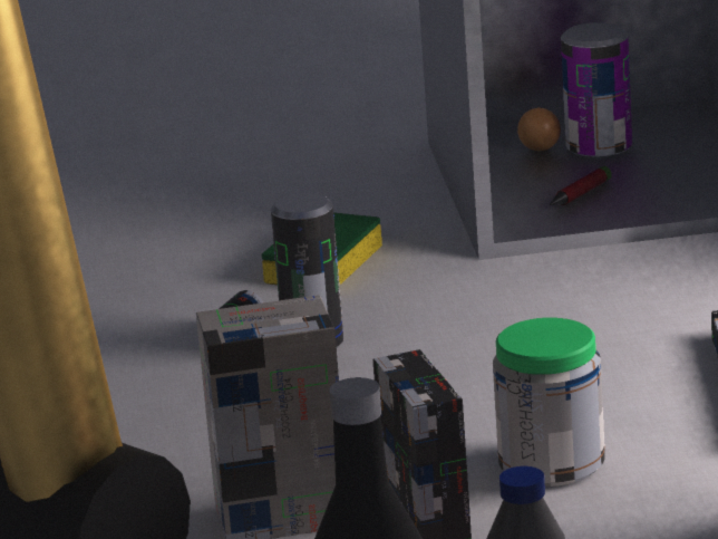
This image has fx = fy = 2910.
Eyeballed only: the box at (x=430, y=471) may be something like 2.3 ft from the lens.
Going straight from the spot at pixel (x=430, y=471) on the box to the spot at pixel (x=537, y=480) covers 0.4 ft.
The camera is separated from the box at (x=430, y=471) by 6.7 ft.
